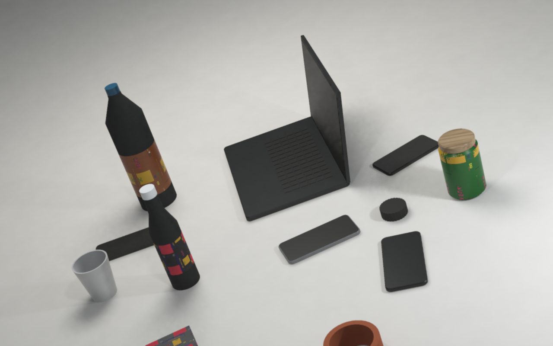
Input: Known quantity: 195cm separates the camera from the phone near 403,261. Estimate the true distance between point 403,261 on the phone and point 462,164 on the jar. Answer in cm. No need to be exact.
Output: The straight-line distance between point 403,261 on the phone and point 462,164 on the jar is 26cm.
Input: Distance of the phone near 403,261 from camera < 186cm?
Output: No.
